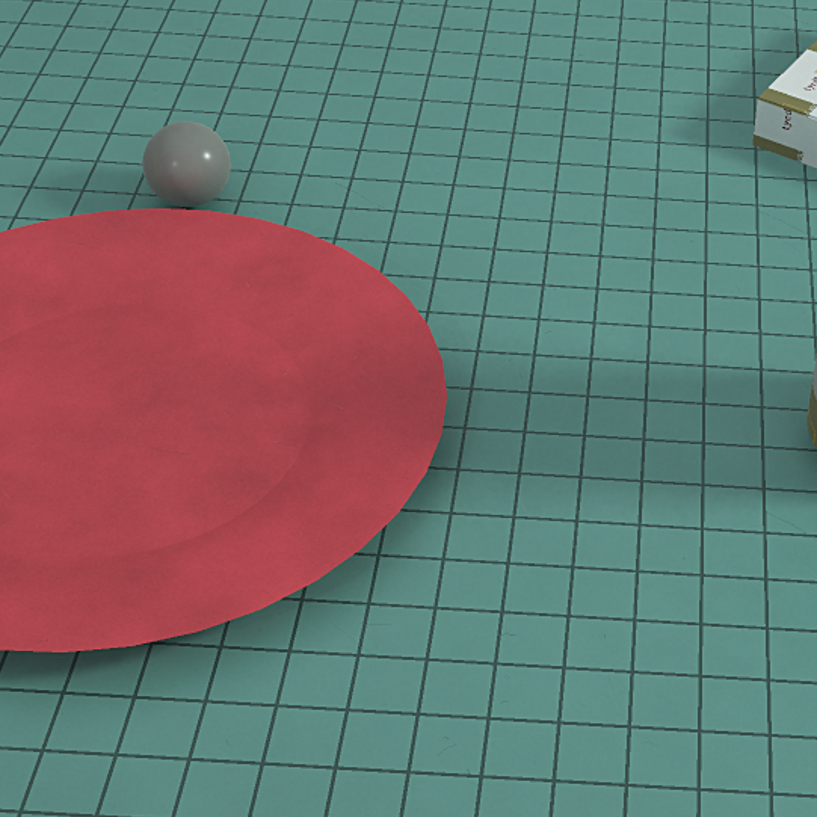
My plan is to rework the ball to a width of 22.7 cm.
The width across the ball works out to 3.8 cm.
